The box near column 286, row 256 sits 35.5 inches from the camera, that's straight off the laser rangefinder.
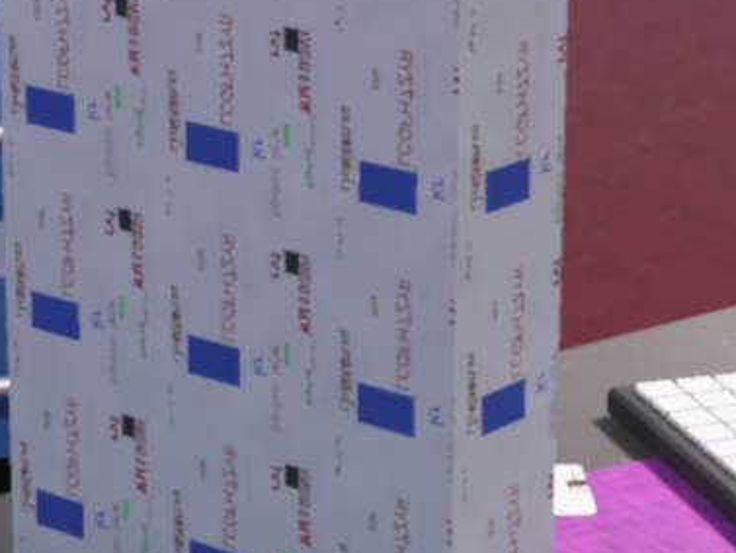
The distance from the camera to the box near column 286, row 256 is 35.5 inches.
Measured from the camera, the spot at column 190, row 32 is 35.6 inches away.
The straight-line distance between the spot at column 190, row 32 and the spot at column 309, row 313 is 3.4 inches.
